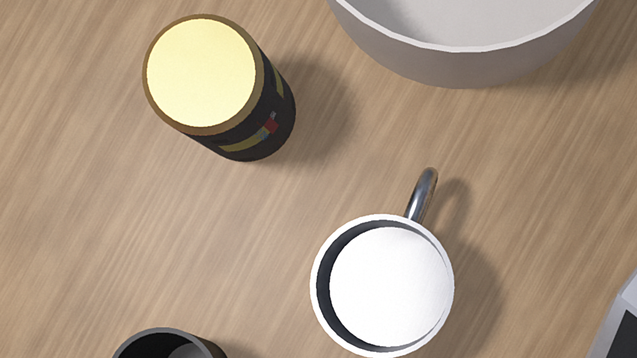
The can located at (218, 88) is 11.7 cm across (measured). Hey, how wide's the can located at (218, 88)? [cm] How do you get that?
Real size = 11.7 cm (your figure)
There's nothing to calculate: the width is 11.7 cm.
